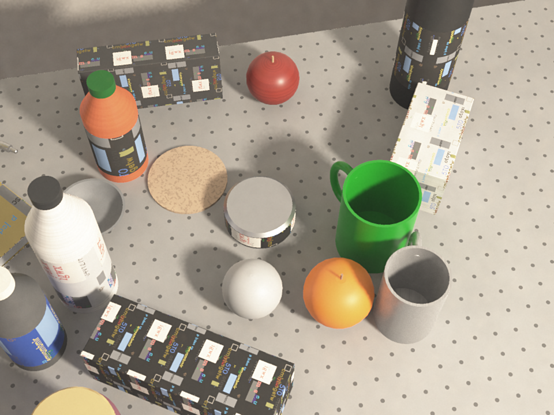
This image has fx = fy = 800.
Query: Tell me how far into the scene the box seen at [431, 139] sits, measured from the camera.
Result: 929 millimeters
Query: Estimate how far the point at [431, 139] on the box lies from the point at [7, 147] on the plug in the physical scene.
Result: 524 millimeters
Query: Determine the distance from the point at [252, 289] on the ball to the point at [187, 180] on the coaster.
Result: 203 millimeters
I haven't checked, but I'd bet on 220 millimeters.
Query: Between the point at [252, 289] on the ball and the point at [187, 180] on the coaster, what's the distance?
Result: 203 millimeters
